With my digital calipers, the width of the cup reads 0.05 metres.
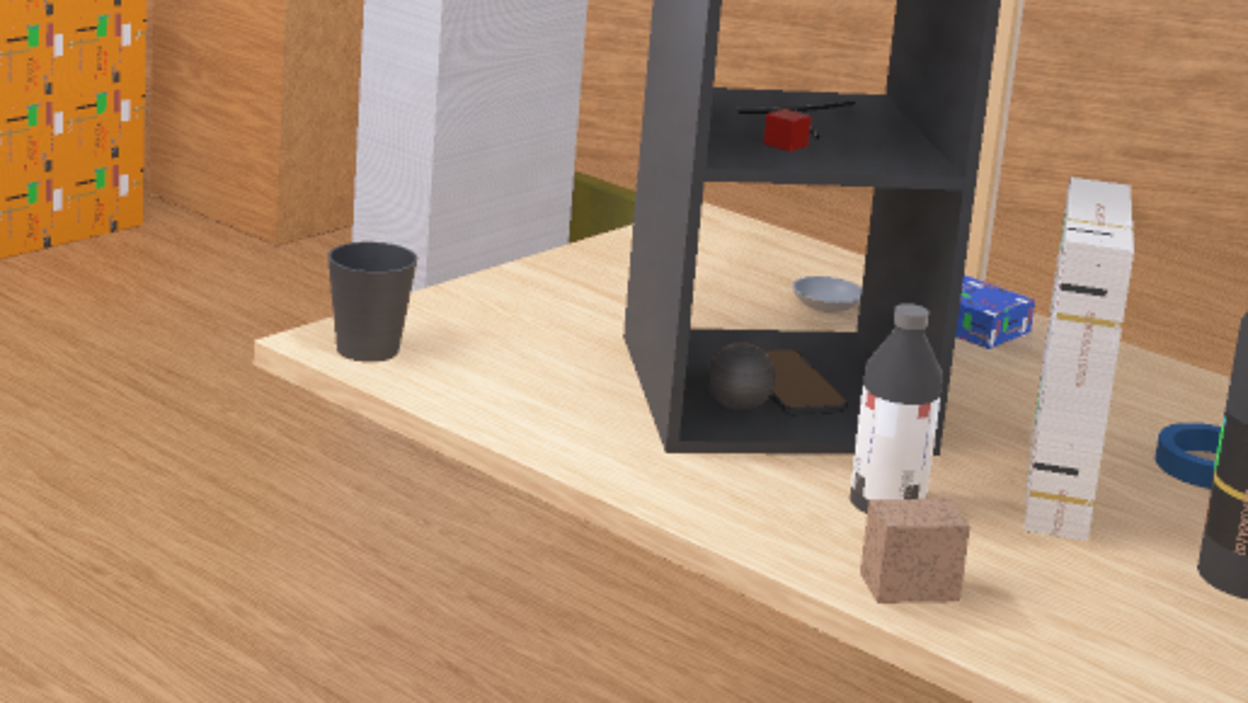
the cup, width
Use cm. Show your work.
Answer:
Physical size ≈ 5.0 cm (as stated)
Answer: 5.0 cm
